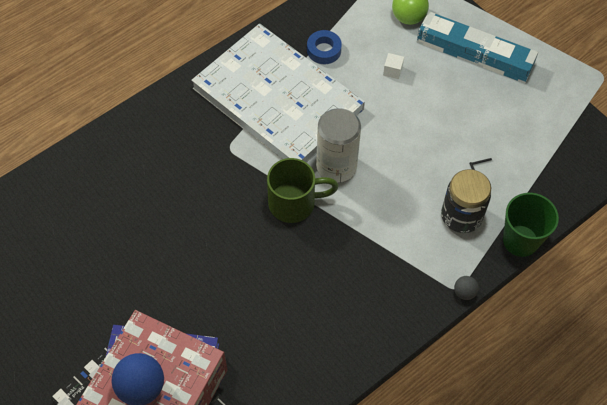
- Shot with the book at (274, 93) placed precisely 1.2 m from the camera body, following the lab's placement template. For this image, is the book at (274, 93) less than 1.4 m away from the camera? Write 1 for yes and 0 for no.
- 1
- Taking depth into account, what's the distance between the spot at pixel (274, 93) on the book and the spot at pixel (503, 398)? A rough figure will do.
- It comes to 0.8 m.
